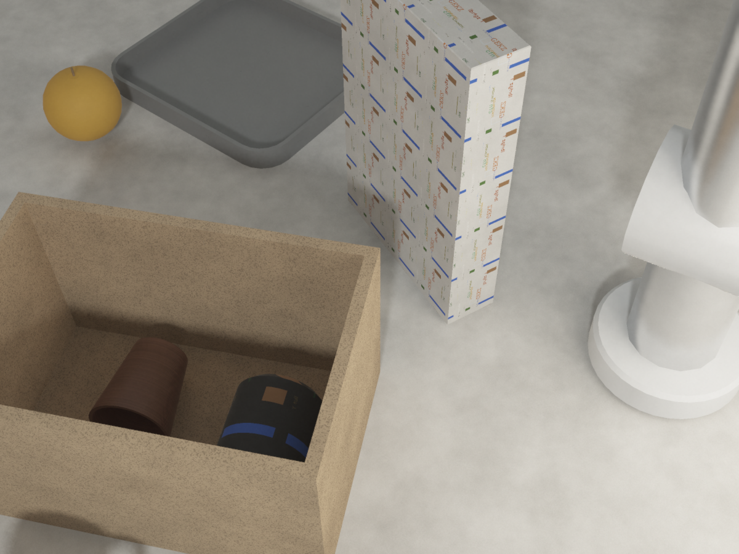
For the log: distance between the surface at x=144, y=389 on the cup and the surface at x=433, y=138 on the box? around 310 mm
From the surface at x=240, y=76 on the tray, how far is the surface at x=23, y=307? around 450 mm
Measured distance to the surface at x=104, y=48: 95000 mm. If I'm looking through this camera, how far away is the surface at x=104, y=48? Roughly 1159 mm. The 95000 mm figure must have the wrong number or unit.
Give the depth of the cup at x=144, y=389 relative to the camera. around 761 mm
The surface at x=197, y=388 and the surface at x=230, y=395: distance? around 31 mm
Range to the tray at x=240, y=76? around 1117 mm
